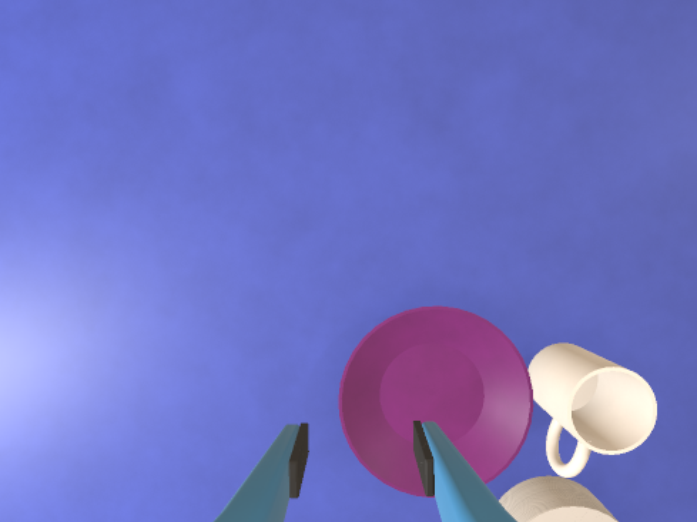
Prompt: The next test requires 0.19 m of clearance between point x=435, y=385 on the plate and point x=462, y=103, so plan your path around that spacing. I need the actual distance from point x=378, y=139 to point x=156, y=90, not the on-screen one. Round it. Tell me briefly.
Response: Straight-line distance, point x=378, y=139 to point x=156, y=90: 0.21 m.

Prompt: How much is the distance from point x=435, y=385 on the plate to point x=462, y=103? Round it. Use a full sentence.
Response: As the crow flies, point x=435, y=385 on the plate to point x=462, y=103 is 0.26 m.

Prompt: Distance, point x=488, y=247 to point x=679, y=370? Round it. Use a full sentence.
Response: In the real scene, point x=488, y=247 and point x=679, y=370 are separated by 0.21 m, point to point.

